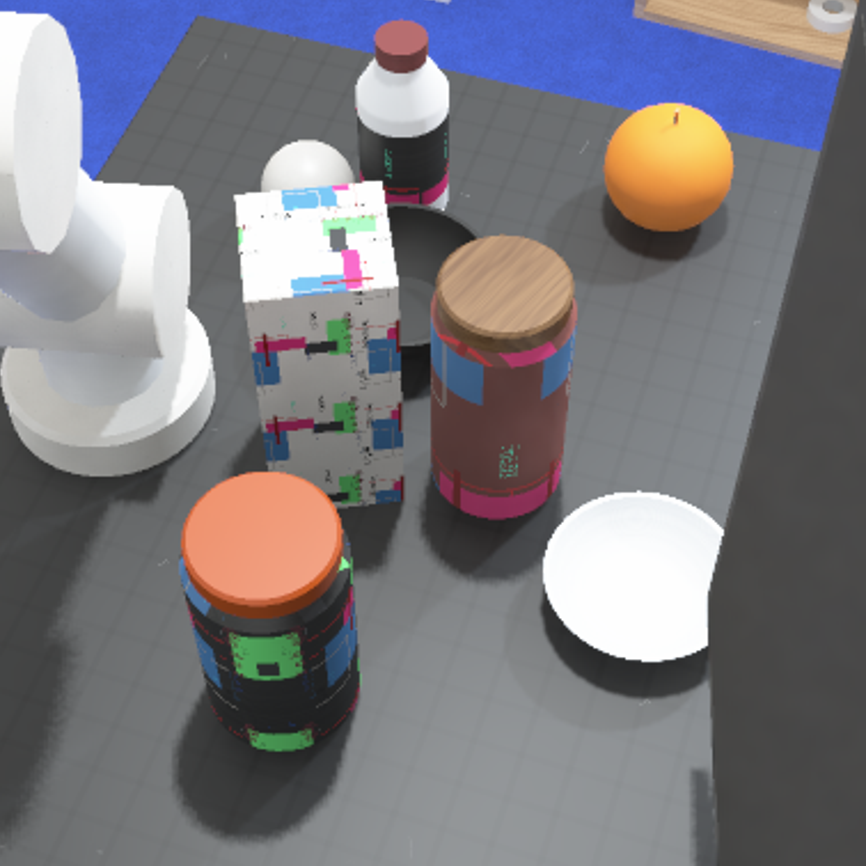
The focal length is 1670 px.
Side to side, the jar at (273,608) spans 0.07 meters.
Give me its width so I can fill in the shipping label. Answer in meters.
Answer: The physical width of the jar at (273,608) comes out to 0.07 meters.
